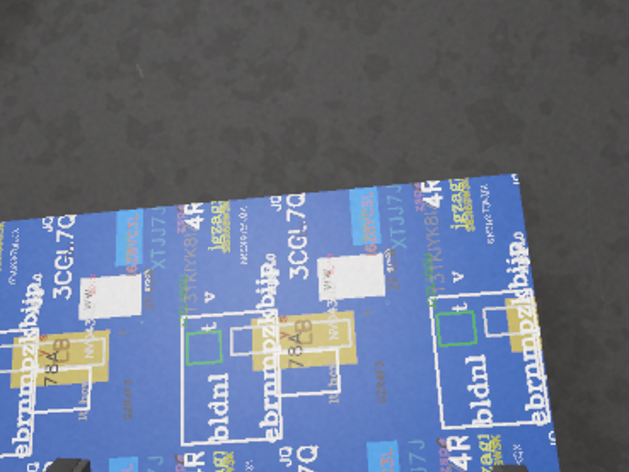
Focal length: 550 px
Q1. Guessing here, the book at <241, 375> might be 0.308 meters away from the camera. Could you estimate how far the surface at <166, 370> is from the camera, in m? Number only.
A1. 0.157

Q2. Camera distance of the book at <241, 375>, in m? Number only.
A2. 0.153

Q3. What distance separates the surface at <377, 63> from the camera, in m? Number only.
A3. 0.198

